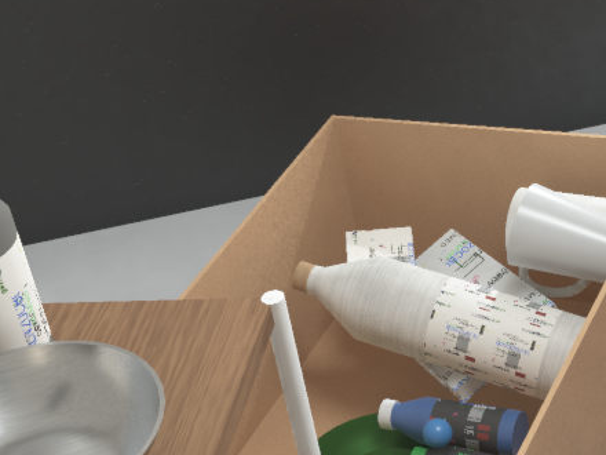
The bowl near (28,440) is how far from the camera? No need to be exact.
37 inches
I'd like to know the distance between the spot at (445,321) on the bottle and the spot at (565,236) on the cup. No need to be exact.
6 inches
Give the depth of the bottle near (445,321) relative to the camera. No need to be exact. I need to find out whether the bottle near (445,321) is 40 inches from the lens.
60 inches
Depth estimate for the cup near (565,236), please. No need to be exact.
60 inches
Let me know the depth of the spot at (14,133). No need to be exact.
80 inches
